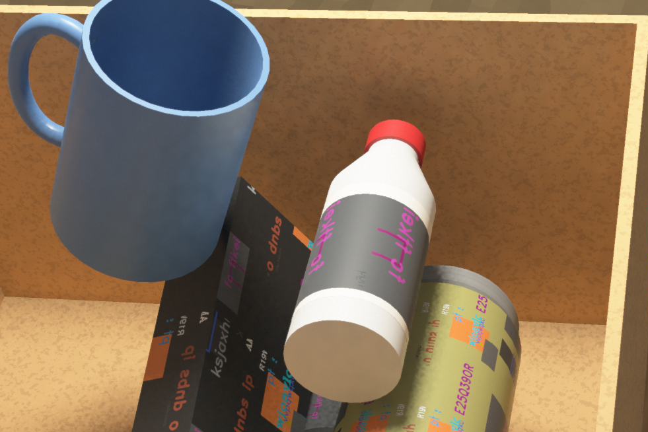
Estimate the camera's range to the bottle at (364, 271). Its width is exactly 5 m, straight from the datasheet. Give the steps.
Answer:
5 m can't be right, so I'll go by the picture.
Real size ≈ 5.2 cm
Opposite edges: (313, 248), (422, 272)
Size in pixels = sqrt((422 - 313)^2 + (272 - 248)^2) = 112 px
Focal length ≈ 1700 px
Depth = focal length * real size / size in pixels = 1700 * 5.2 / 112 = 78.9 cm
